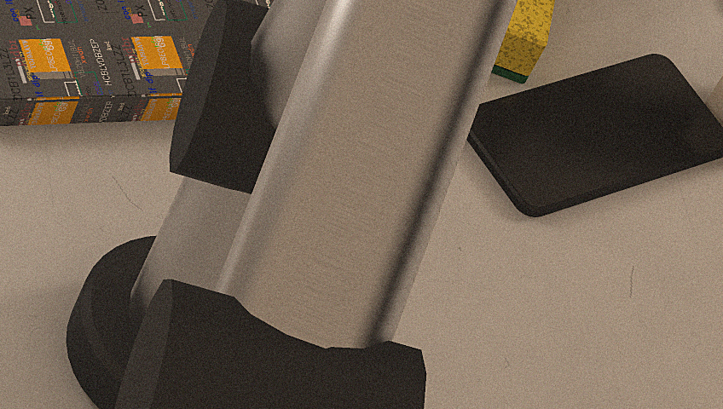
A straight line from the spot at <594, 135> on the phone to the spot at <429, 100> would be 66.4 cm long.
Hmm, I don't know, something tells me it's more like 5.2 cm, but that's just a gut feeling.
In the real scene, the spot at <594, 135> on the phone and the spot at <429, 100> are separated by 66.4 cm, point to point.
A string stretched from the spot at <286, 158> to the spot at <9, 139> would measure 54.3 cm.
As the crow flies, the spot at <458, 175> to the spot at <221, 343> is 66.3 cm.
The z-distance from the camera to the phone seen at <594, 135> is 170.3 cm.
